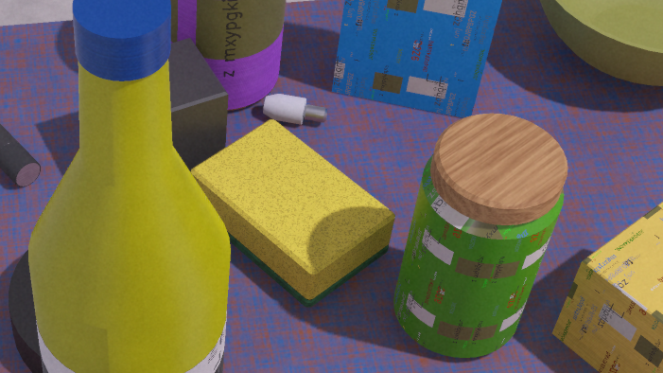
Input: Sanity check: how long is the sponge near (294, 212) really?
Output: The true length of the sponge near (294, 212), not its pixel size, is 10.4 cm.
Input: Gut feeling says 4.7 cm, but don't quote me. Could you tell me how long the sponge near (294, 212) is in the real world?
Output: The true length of the sponge near (294, 212), not its pixel size, is 10.4 cm.
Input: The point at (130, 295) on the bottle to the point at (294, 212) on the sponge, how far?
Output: Between the point at (130, 295) on the bottle and the point at (294, 212) on the sponge, the distance is 26.4 cm.
